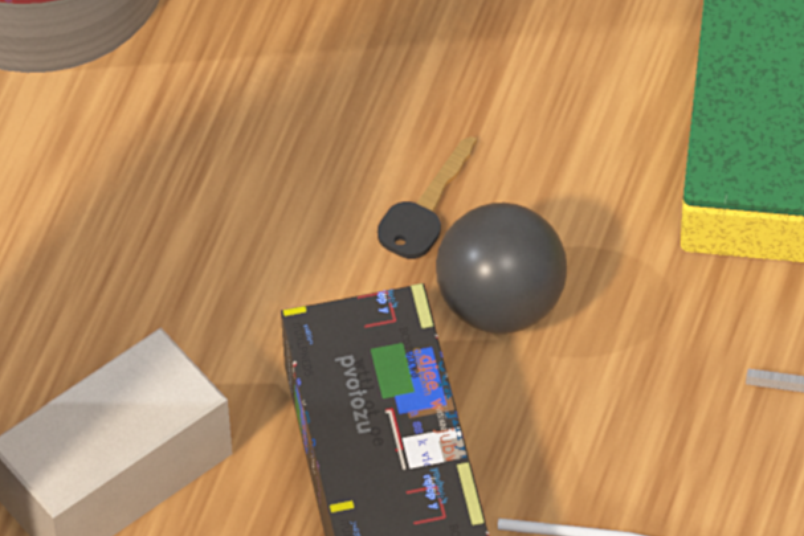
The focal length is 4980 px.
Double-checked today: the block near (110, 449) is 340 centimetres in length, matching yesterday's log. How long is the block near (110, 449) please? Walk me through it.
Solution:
340 centimetres can't be right, so I'll go by the picture.
Distance ≈ 157.3 cm
Edges: (12, 515), (208, 381)
Apparent size = √((208 − 12)² + (515 − 381)²) = 237 px
Real size = distance × apparent size ÷ focal length = 157.3 × 237 ÷ 4980 = 7.5 cm
